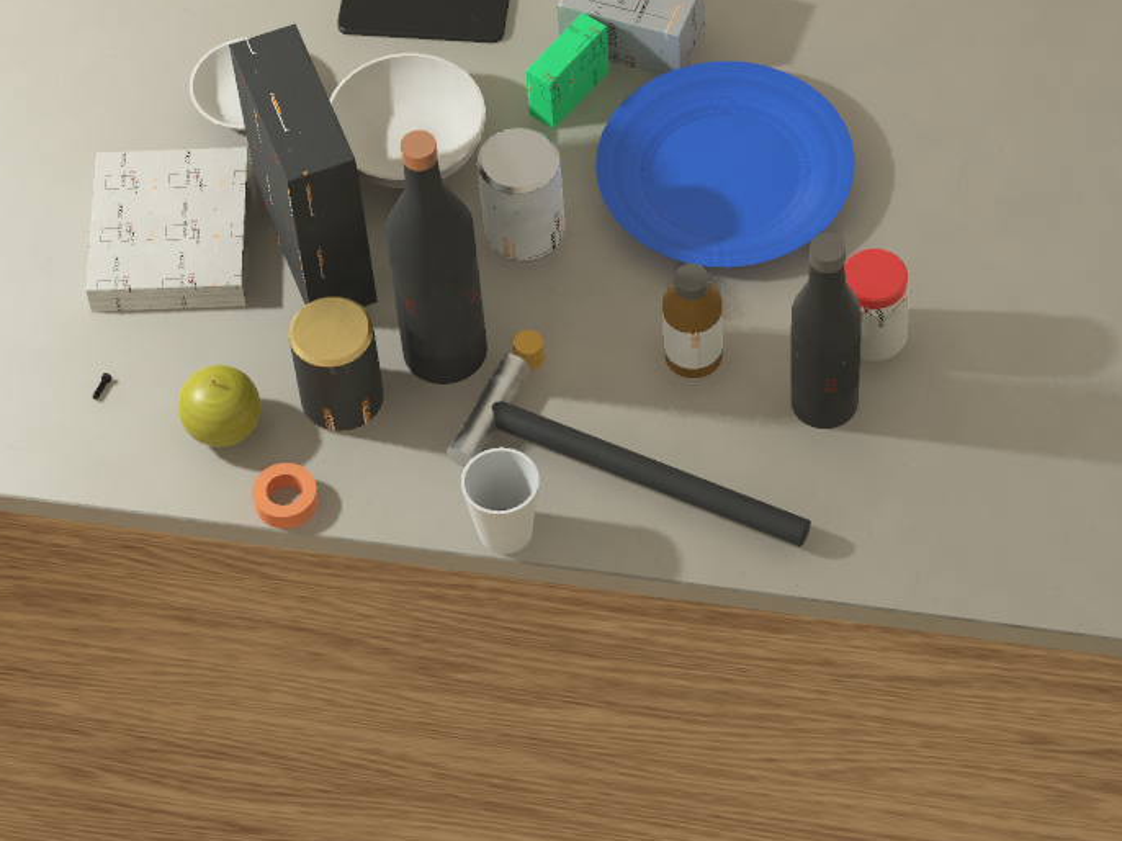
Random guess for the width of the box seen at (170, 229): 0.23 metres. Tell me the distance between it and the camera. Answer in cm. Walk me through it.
Actual size ≈ 14.5 cm
Endpoints: (90, 229), (249, 229)
Size in the image = 249 - 90 = 159 px
Focal length ≈ 3730 px
Distance = focal length · actual size / size in the image = 3730 · 14.5 / 159 = 340.2 cm
